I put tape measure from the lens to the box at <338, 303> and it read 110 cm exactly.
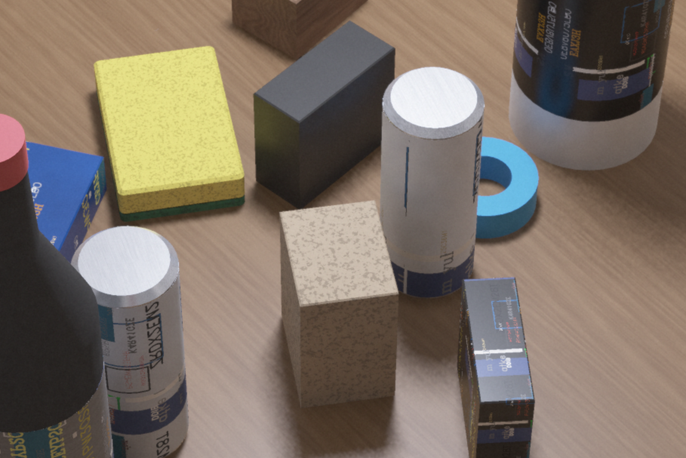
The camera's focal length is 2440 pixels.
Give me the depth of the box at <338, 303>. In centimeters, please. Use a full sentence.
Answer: The depth of the box at <338, 303> is 110 cm.
